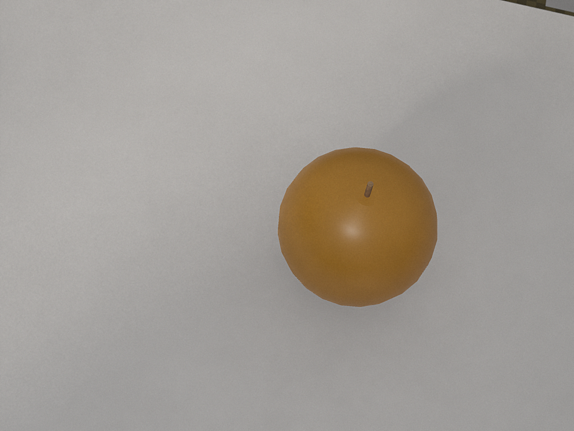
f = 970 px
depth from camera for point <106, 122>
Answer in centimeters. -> approx. 48.3 centimetres
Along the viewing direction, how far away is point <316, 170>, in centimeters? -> approx. 41.5 centimetres
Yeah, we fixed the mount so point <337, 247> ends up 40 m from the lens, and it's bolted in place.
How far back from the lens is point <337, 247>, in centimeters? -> I think there's been a mix-up: it looks like 39.9 centimetres, not 40 m.
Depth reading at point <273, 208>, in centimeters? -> approx. 46.9 centimetres
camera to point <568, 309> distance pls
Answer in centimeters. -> approx. 45.6 centimetres
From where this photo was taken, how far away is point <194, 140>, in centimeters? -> approx. 48.1 centimetres
